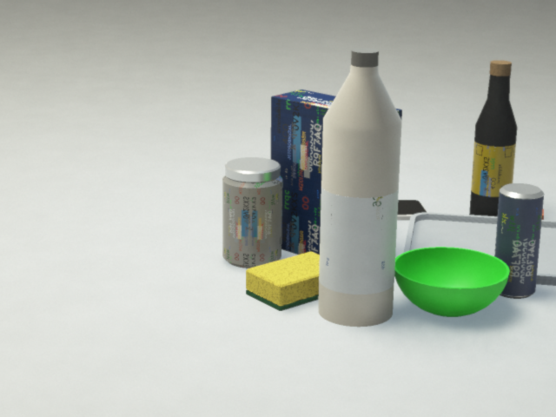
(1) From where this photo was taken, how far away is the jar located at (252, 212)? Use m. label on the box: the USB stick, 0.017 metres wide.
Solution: It's 1.47 metres away.
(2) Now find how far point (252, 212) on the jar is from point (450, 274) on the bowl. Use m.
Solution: 0.26 metres
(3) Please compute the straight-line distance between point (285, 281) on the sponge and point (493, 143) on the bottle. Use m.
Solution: The distance is about 0.45 metres.
